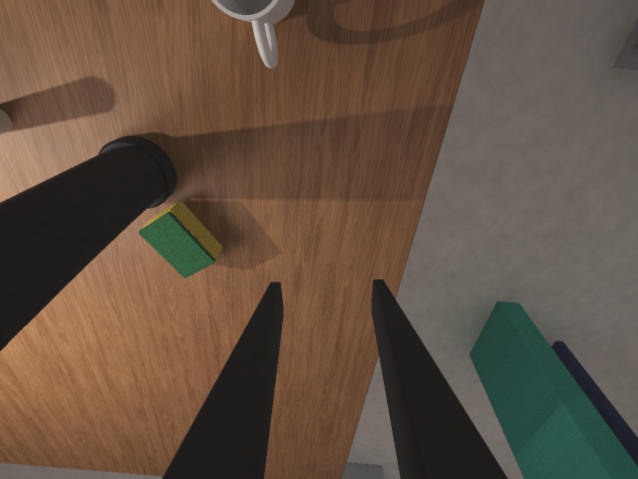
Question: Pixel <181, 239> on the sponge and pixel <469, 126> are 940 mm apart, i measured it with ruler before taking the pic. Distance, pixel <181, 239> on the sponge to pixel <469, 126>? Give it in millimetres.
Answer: 940 mm

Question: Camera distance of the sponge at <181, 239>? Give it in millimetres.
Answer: 355 mm

